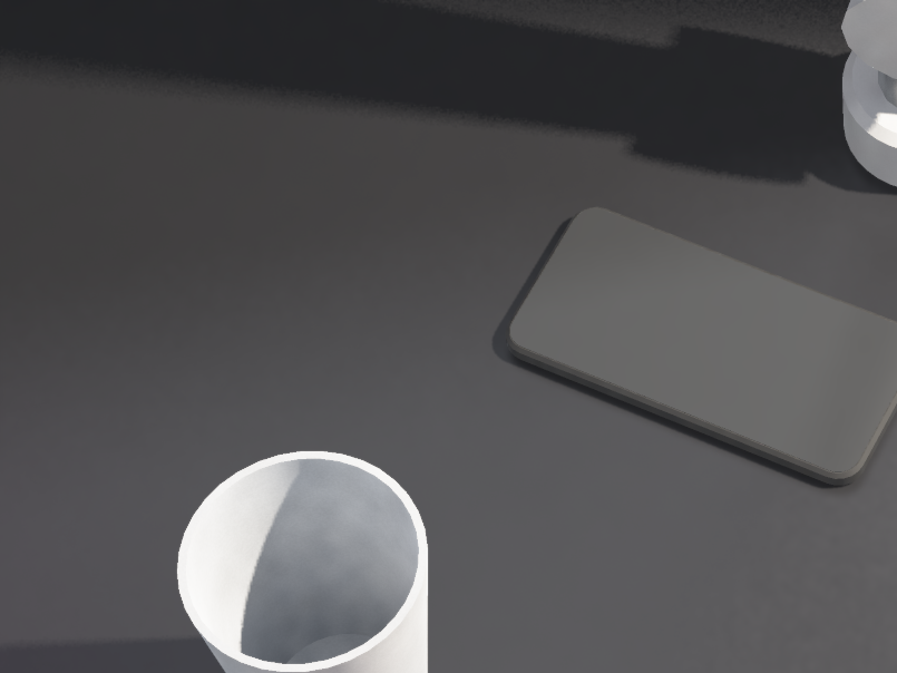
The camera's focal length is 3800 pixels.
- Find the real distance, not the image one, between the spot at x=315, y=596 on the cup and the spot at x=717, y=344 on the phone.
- Roughly 0.6 feet.
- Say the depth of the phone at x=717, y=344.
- It's about 4.8 feet away.
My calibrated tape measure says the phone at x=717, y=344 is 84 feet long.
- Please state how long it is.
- It looks closer to 0.5 feet, so I'd double-check that 84 feet.
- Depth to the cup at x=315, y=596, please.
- Roughly 4.6 feet.
